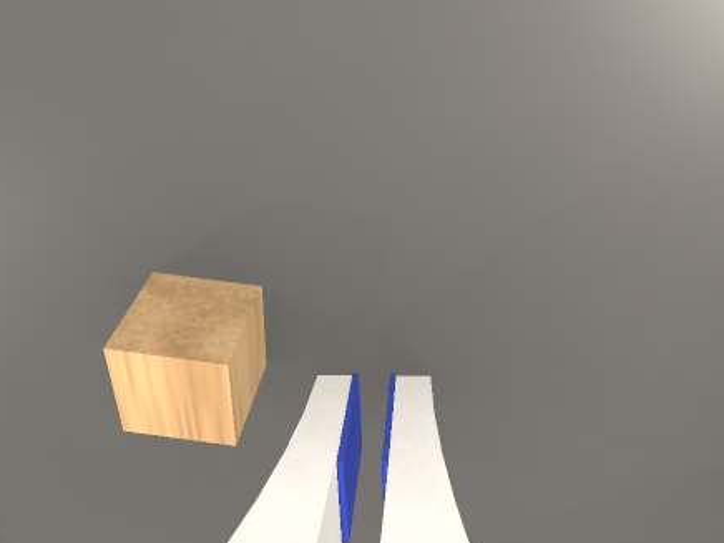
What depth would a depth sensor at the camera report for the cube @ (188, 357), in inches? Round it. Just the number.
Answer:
4
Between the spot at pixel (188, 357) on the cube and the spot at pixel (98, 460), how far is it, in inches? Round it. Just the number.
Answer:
3
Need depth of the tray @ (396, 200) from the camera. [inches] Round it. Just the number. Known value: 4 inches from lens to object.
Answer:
4
